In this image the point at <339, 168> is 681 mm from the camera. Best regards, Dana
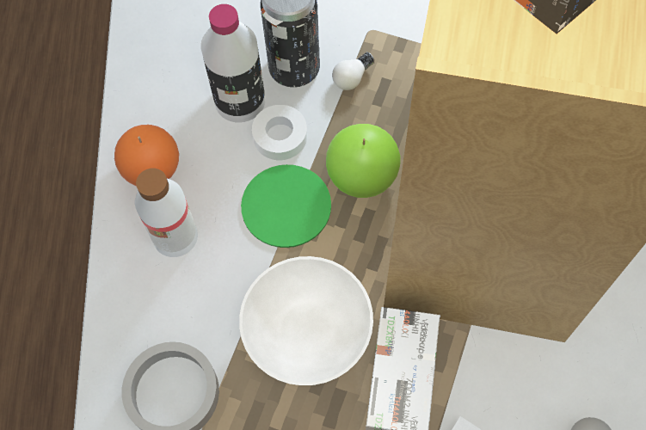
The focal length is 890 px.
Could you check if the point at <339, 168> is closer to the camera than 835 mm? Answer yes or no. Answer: yes
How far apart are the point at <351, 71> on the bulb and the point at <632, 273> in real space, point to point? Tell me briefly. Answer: It comes to 279 mm.
